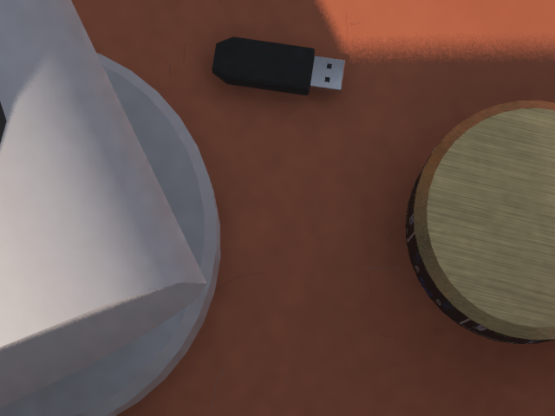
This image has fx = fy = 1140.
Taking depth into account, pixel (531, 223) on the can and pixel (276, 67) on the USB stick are 0.111 m apart.
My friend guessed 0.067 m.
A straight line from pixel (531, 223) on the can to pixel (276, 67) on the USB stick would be 0.111 m long.
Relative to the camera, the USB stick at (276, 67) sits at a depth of 0.427 m.
